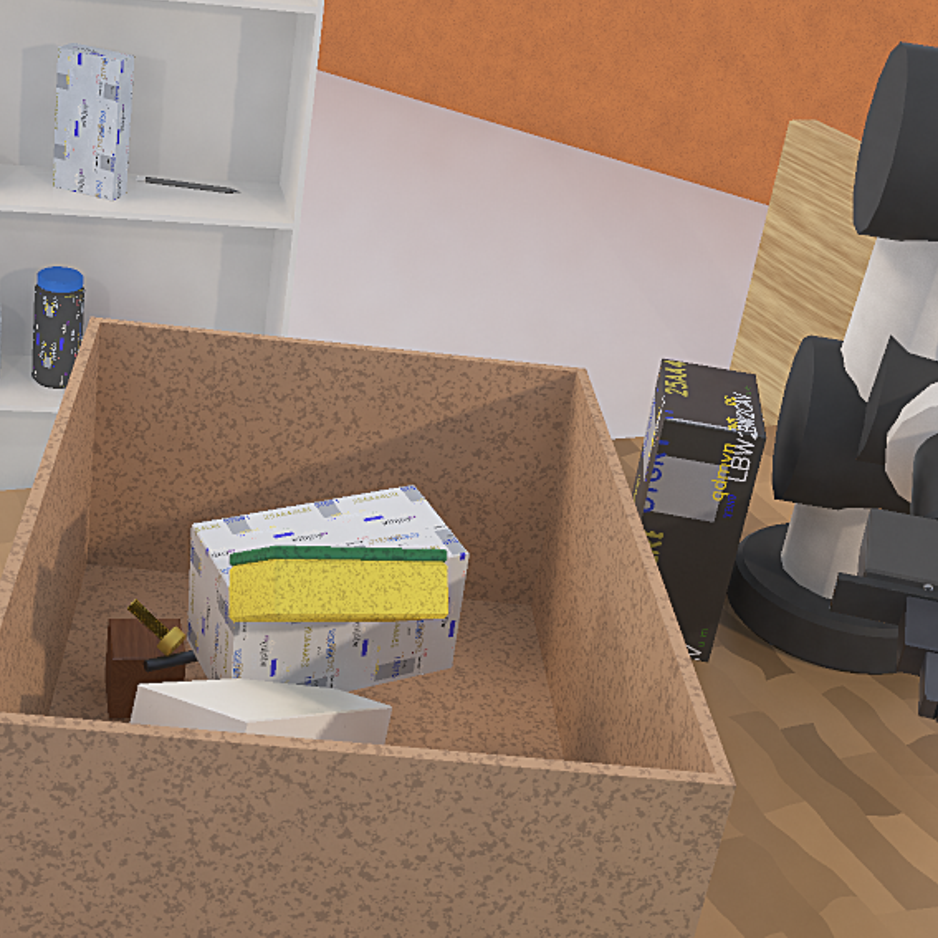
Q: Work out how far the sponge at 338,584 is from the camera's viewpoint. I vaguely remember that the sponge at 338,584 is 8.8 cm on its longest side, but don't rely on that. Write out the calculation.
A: Actual size ≈ 10.1 cm
Endpoints: (229, 583), (447, 583)
Apparent size = 447 - 229 = 218 px
Focal length ≈ 1620 px
Depth = focal length * actual size / apparent size = 1620 * 10.1 / 218 = 75.1 cm
